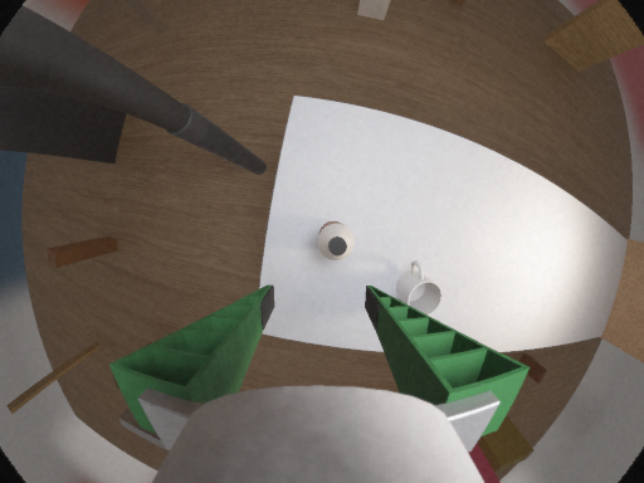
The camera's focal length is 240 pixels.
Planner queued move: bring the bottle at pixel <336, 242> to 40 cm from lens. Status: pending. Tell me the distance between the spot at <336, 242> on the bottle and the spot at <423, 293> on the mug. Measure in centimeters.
31.8
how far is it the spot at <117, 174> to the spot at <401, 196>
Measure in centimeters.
199.4
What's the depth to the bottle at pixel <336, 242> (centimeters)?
38.2
